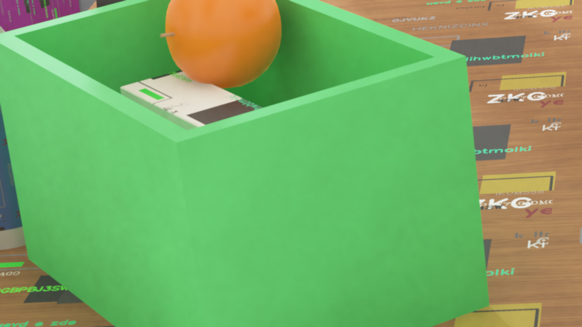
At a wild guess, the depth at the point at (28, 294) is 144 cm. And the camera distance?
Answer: 143 cm
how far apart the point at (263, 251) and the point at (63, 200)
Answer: 21 cm
